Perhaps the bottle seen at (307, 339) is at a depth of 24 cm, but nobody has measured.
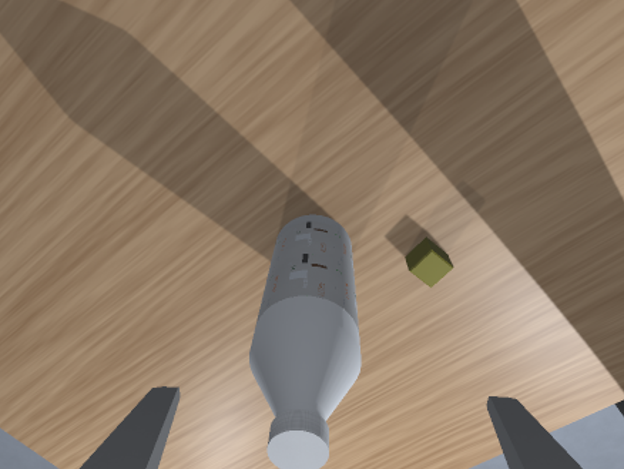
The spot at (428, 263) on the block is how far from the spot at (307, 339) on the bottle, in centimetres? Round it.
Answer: 17
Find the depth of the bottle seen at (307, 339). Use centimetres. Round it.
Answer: 26
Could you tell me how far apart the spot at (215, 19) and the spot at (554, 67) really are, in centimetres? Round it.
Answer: 25
